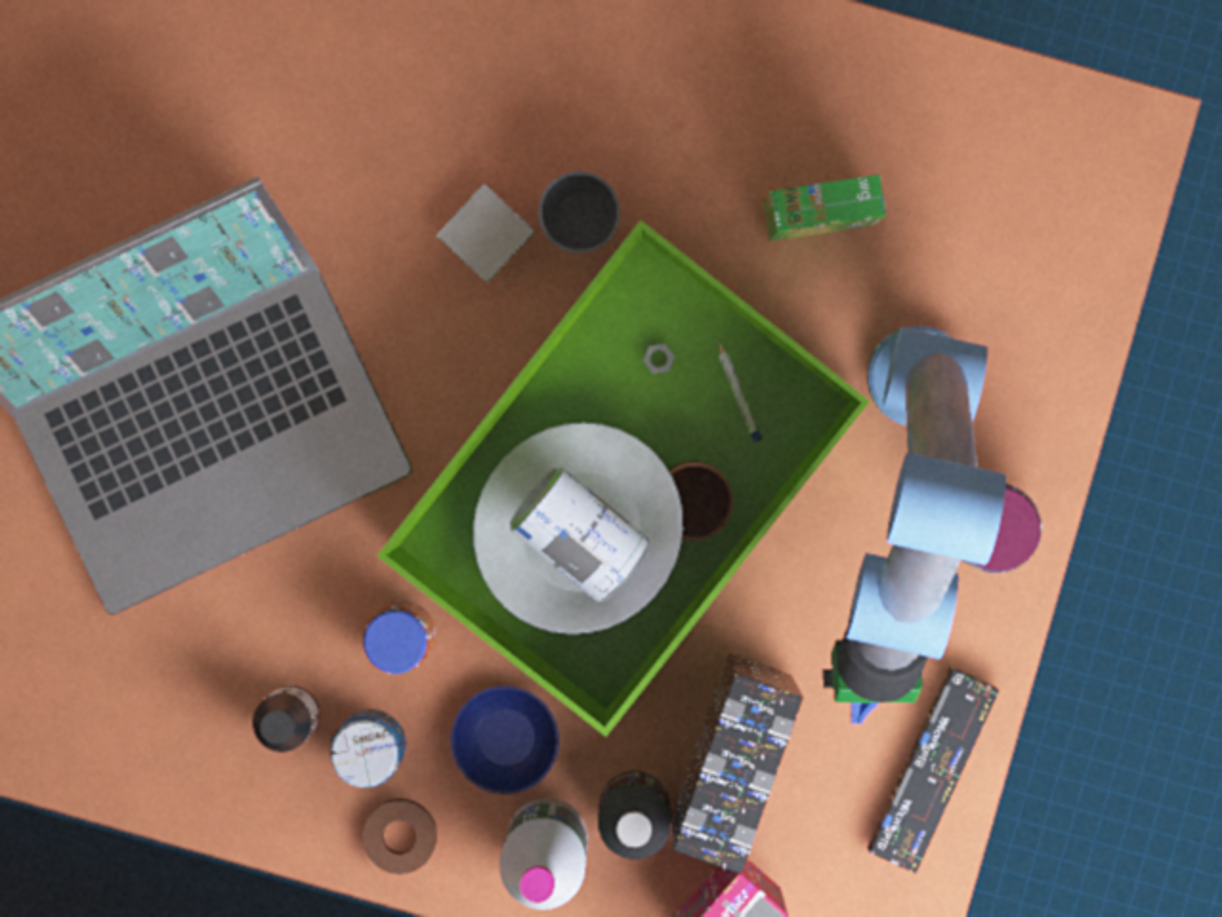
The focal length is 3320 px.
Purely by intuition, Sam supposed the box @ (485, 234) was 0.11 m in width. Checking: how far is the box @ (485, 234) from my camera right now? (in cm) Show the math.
Real size ≈ 6.4 cm
Edge pixels: (461, 210), (511, 257)
Apparent size = √((511 - 461)² + (257 - 210)²) = 69 px
Distance from the camera = focal length × real size / apparent size = 3320 × 6.4 / 69 = 307.9 cm
